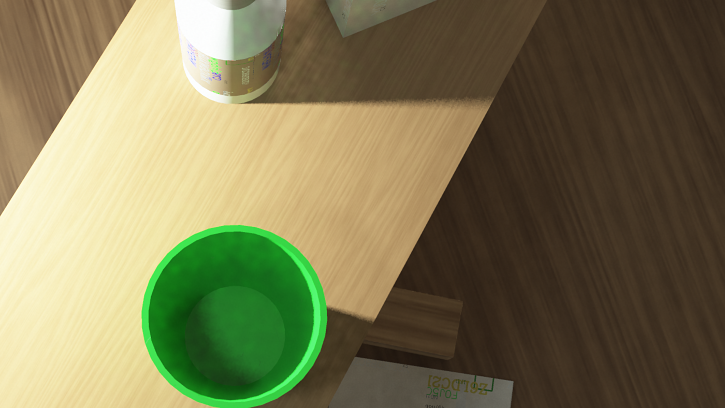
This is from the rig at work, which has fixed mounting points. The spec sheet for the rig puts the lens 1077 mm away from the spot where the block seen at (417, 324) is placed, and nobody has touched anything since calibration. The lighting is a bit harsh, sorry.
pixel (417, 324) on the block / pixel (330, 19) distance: 452 mm
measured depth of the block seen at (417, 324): 1077 mm
